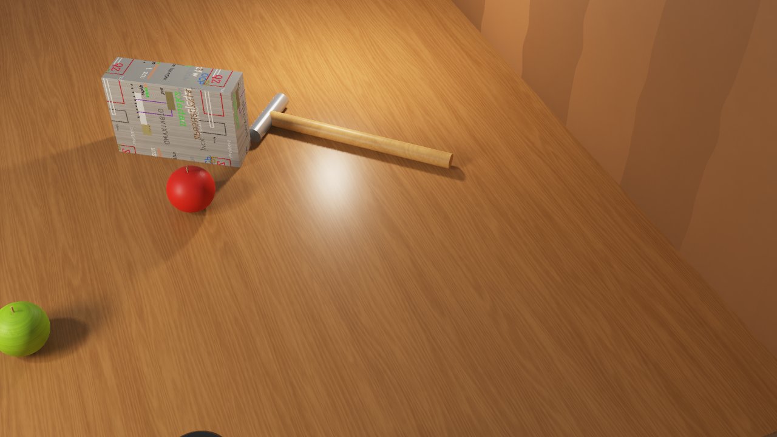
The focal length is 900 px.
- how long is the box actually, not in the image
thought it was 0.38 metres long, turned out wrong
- about 0.22 metres
